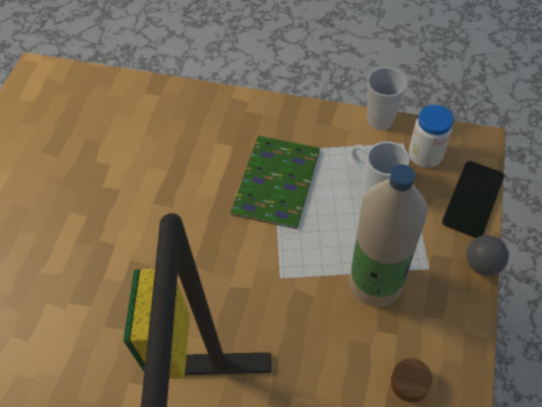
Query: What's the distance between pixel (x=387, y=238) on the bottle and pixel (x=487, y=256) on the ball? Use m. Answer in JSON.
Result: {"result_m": 0.254}
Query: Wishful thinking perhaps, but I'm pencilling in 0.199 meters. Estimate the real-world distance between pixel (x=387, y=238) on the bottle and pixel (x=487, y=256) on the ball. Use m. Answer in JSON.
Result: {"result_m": 0.254}
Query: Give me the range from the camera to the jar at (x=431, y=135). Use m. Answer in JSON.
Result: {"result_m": 1.061}
